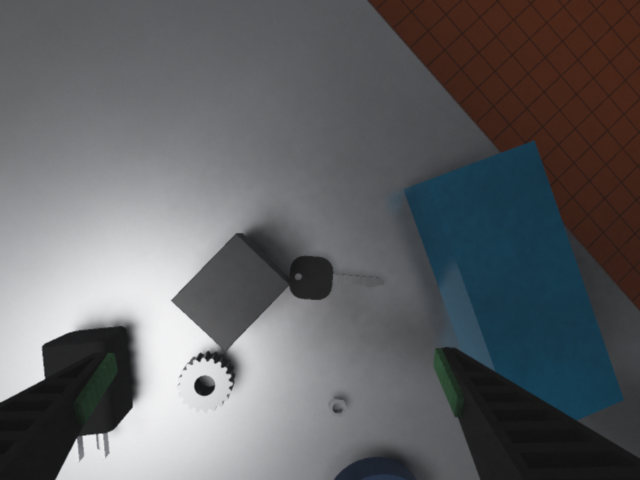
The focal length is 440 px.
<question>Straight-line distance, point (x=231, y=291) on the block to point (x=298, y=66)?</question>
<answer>5.3 inches</answer>
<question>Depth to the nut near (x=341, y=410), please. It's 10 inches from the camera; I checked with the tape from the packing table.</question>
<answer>10 inches</answer>
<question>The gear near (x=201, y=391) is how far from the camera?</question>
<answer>9.5 inches</answer>
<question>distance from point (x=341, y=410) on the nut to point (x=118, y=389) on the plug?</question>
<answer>4.8 inches</answer>
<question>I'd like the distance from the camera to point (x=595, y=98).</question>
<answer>37 inches</answer>
